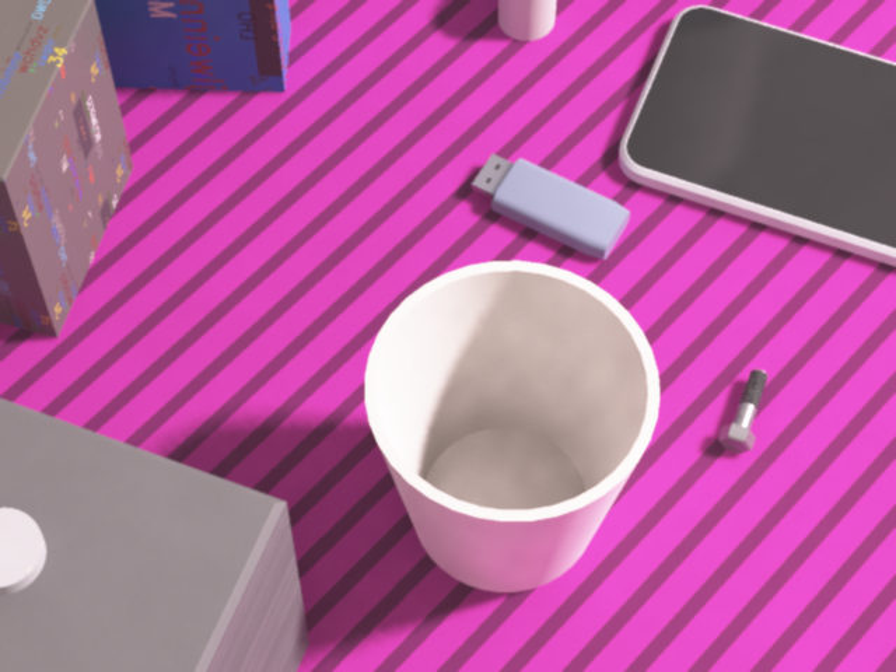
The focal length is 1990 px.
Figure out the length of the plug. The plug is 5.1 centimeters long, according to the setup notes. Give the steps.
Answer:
True span: about 5.1 cm (given)
Answer: 5.1 cm
